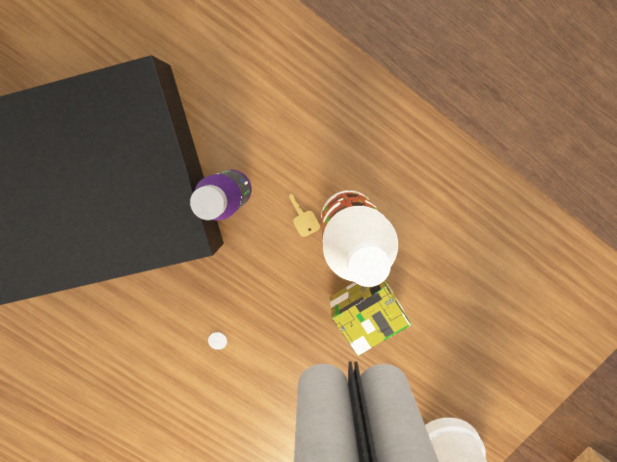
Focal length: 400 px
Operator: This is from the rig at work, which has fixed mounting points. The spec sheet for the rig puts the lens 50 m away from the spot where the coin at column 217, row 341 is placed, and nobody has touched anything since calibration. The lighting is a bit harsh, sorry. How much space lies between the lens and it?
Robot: That 50 m doesn't fit this picture. I'd estimate 50.3 cm.
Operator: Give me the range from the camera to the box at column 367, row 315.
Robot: 42.8 cm.
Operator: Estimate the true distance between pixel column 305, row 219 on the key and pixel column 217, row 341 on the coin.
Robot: 19.2 cm.
